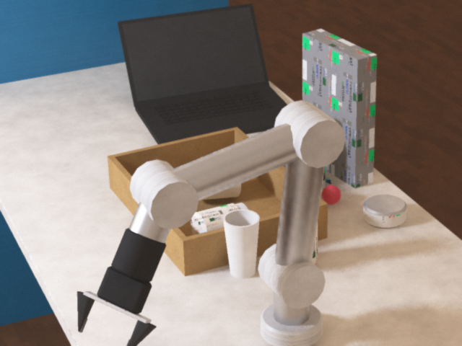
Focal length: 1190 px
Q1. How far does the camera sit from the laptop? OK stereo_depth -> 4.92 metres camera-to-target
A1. 4.92 metres

